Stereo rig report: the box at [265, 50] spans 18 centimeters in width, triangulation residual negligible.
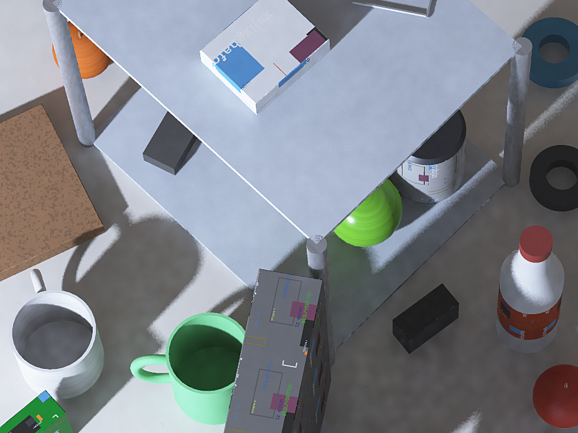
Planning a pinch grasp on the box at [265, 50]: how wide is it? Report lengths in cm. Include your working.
True span = 18.0 cm (as stated)
There's nothing to calculate: the width is 18.0 cm.
